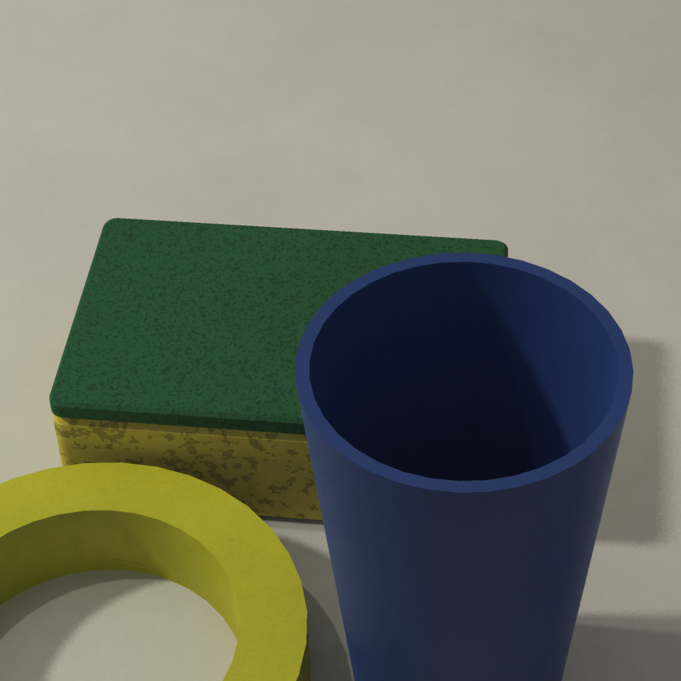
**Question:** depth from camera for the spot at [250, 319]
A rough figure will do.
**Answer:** The spot at [250, 319] sits about 52 centimeters away.

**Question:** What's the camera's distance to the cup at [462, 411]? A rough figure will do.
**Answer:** About 45 centimeters.

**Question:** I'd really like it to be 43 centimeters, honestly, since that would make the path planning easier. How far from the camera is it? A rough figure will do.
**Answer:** Its depth is about 45 centimeters.

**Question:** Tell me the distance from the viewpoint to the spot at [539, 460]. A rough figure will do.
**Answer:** The depth is 45 centimeters.

